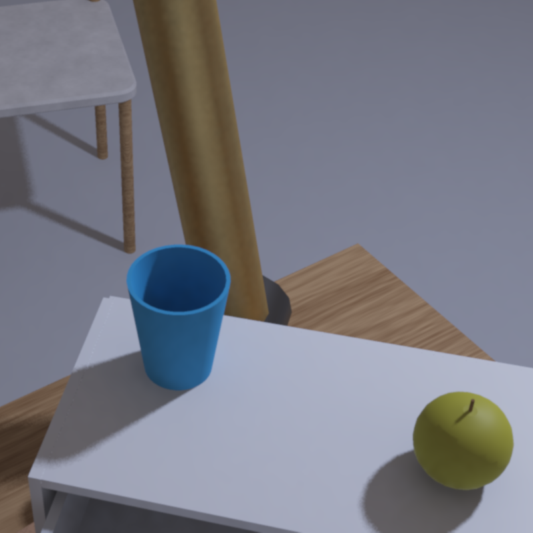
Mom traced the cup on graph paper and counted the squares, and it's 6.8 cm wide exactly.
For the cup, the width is 6.8 cm.
